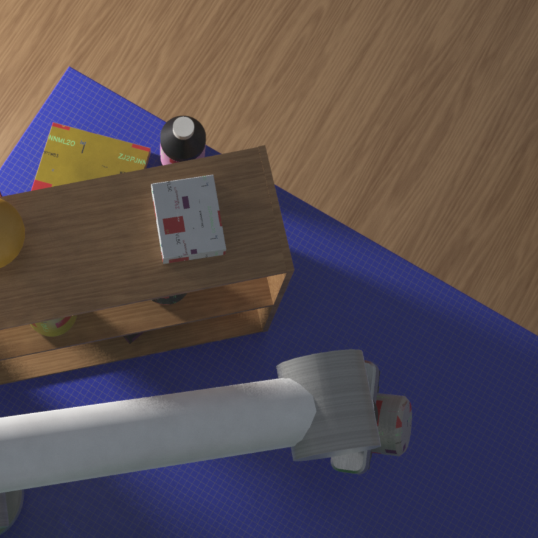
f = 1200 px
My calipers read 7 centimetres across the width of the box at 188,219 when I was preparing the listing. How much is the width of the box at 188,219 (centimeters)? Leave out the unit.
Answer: 7
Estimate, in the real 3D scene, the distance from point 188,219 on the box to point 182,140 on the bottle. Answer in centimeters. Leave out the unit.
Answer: 34
